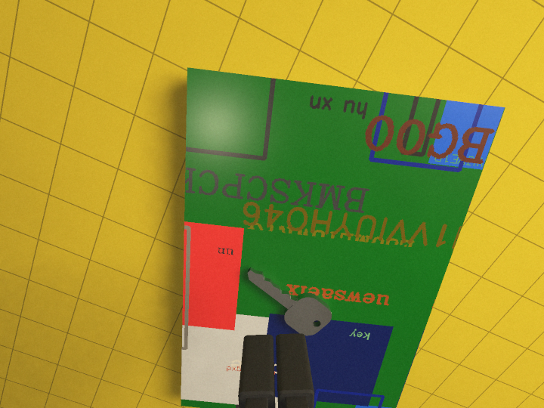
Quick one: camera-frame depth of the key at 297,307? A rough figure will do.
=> 15 cm.
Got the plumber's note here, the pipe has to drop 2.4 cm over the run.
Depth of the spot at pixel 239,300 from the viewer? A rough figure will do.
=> 15 cm.
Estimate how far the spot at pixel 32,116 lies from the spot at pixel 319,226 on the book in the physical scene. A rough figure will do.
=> 14 cm.
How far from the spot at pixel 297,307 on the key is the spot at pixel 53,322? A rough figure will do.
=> 14 cm.
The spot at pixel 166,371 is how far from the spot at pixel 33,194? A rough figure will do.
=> 12 cm.
